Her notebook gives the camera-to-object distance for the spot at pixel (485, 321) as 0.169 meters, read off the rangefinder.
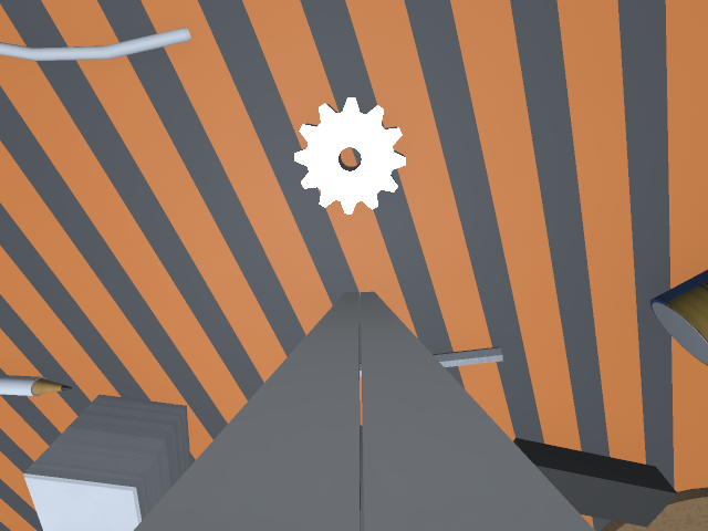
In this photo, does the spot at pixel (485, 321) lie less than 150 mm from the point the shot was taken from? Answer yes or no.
no

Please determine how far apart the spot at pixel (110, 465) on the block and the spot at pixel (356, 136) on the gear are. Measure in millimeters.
182 mm

